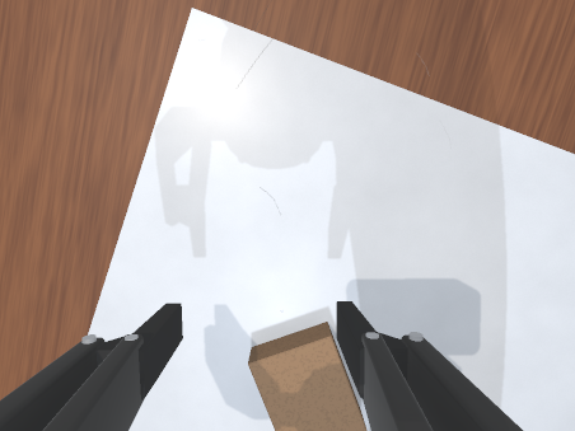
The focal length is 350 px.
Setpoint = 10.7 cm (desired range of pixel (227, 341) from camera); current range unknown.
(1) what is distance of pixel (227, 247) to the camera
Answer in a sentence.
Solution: Relative to the camera, pixel (227, 247) sits at a depth of 22.3 cm.
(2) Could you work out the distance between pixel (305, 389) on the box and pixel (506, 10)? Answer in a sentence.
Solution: From pixel (305, 389) on the box to pixel (506, 10) it is 24.7 cm.
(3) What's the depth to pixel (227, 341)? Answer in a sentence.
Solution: Pixel (227, 341) sits 22.9 cm from the camera.
